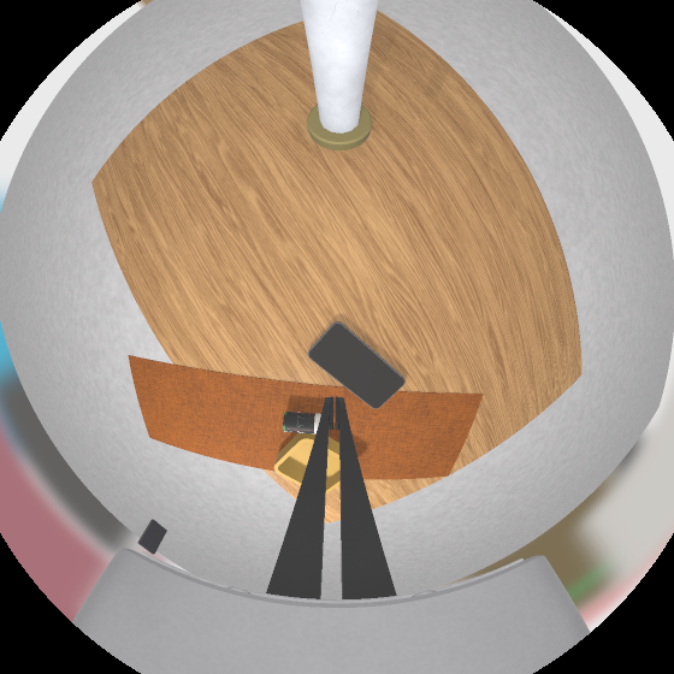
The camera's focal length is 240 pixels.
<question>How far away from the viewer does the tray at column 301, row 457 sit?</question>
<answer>399 millimeters</answer>
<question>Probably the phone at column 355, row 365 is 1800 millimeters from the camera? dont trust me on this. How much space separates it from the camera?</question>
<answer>342 millimeters</answer>
